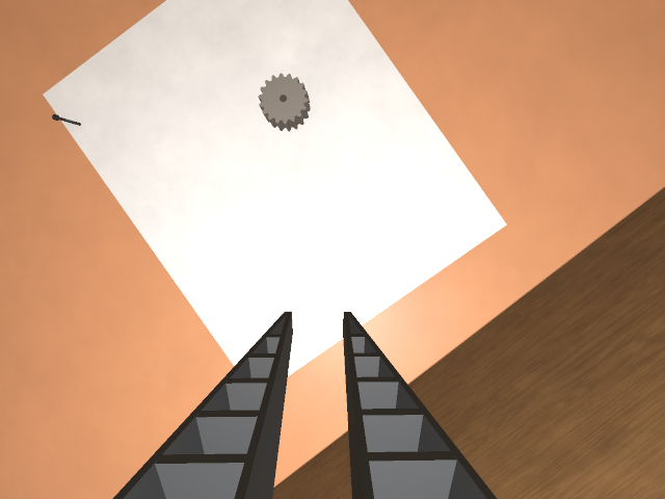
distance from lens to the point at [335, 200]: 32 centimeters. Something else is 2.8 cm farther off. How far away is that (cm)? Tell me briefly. That would be 34.8 cm.
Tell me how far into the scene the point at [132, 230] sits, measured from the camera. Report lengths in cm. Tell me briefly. 33 cm.
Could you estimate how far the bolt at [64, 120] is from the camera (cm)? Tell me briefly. 32.3 cm from the camera.
